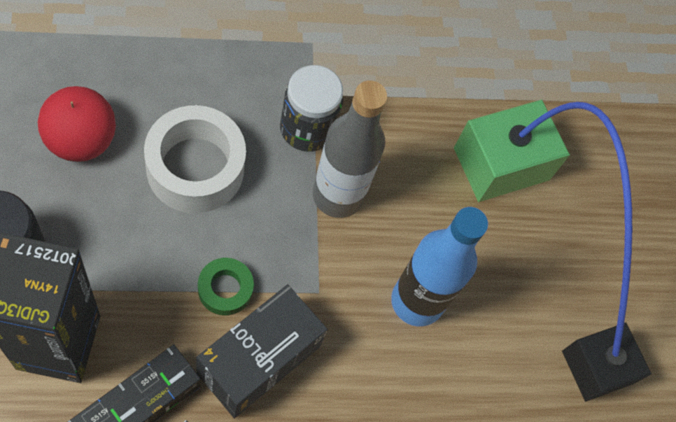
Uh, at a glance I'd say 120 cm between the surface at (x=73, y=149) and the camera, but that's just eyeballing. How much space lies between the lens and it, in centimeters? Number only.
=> 103.1
